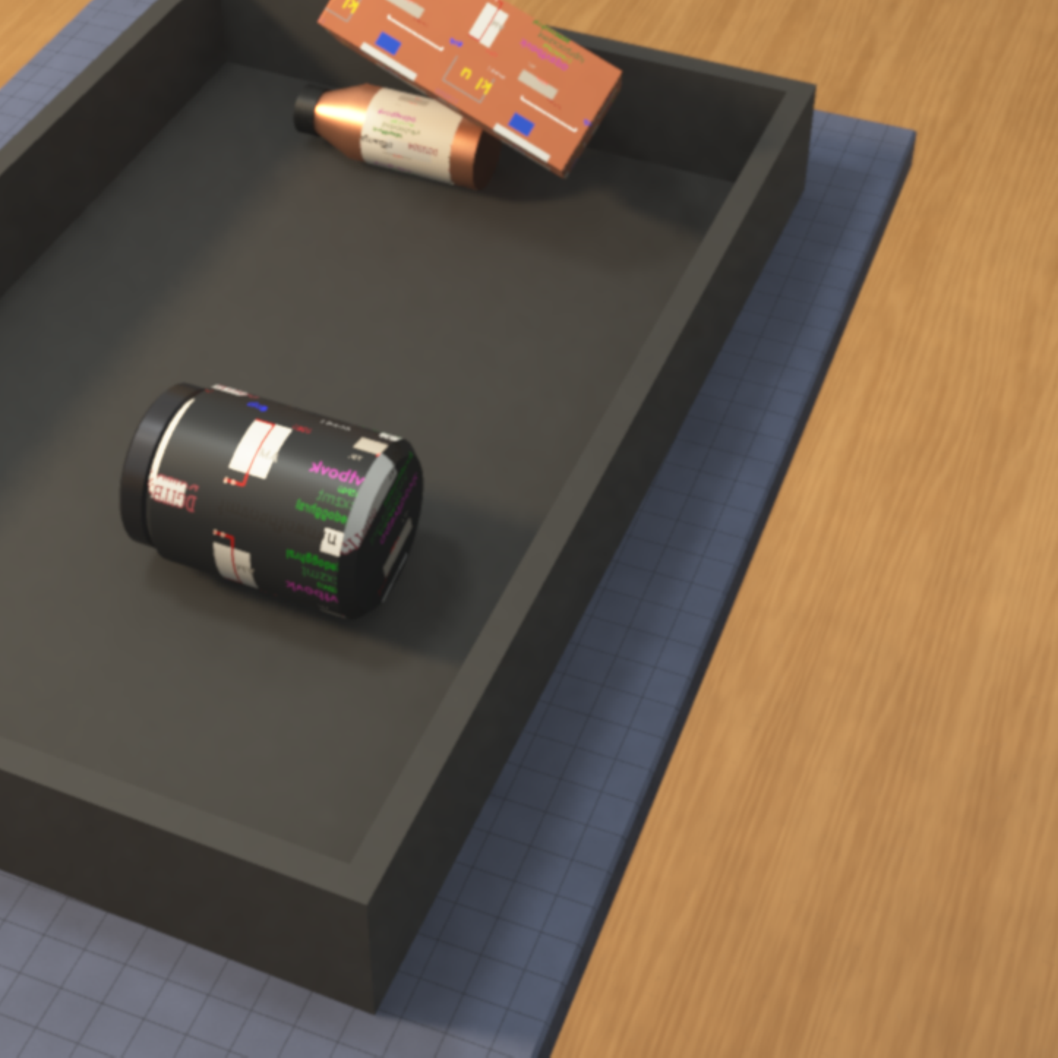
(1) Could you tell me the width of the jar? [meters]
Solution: 0.085 m
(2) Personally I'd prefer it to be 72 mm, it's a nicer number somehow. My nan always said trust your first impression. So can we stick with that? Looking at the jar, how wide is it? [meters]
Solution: 0.085 m
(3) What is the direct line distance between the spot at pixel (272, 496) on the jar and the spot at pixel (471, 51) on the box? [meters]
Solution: 0.303 m
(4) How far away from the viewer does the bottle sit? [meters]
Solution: 1.217 m
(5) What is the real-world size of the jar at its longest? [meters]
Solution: 0.14 m
